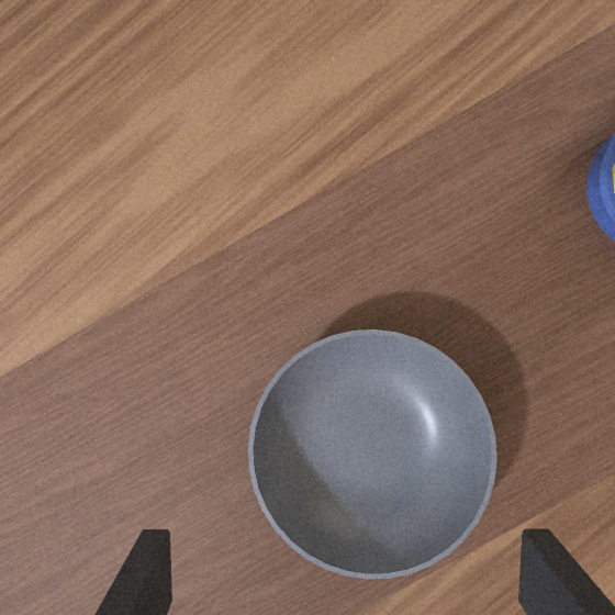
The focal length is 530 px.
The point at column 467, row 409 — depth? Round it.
32 cm or so.
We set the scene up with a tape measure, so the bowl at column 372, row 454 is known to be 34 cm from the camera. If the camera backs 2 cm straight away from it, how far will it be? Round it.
That would be 36 cm.
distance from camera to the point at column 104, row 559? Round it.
The camera is 35 cm from the point at column 104, row 559.
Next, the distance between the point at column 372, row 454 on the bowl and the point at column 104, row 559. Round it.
I get 19 cm.
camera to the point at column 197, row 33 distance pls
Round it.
36 cm.
